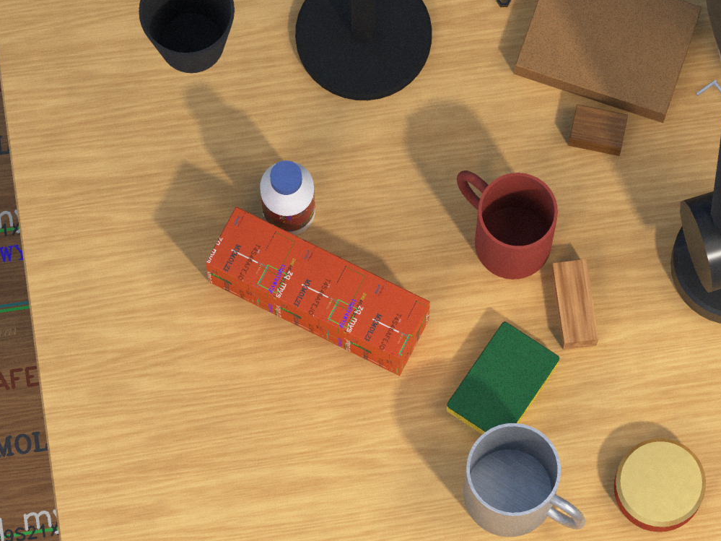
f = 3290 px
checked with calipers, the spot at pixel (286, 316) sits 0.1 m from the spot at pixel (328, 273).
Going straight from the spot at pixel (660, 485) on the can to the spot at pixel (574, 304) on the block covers 0.26 m.
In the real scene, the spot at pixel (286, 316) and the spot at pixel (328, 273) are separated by 0.1 m, point to point.
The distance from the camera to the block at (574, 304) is 4.27 m.
